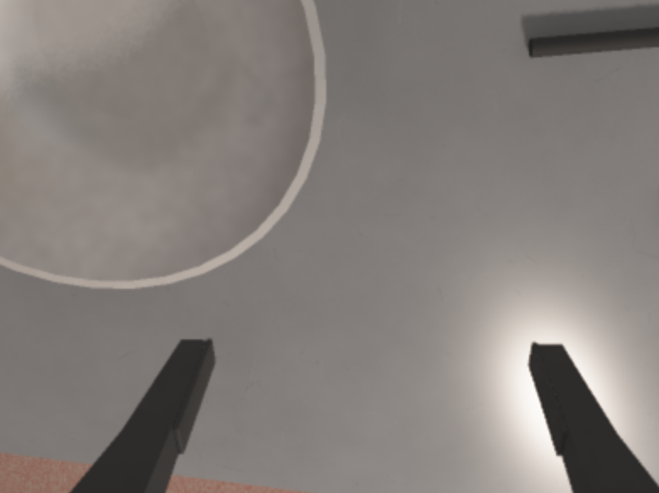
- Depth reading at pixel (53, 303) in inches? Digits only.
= 10.6
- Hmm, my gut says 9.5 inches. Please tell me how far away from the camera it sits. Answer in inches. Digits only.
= 10.6
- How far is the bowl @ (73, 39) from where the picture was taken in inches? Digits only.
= 7.9
